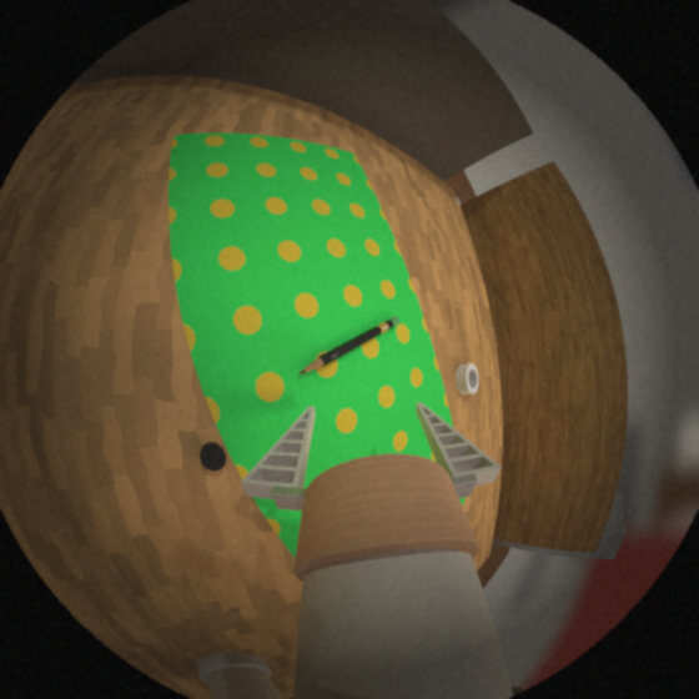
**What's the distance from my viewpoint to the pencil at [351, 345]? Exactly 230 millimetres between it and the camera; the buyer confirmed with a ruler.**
230 millimetres

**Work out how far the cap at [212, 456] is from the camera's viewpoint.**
142 millimetres

